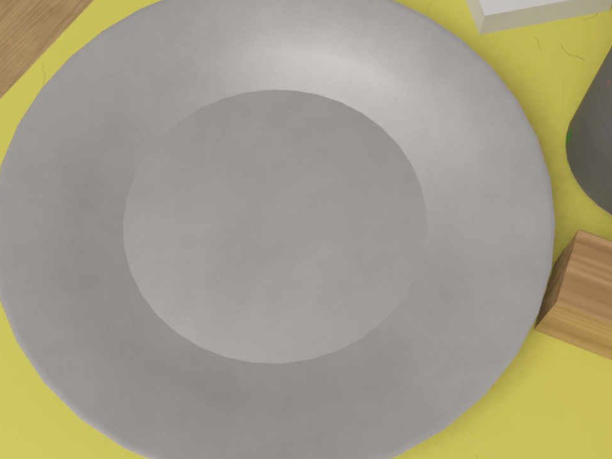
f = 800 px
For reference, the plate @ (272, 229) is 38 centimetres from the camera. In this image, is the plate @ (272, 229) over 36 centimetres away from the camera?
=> Yes.
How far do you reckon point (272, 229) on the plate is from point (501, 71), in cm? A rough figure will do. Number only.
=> 15
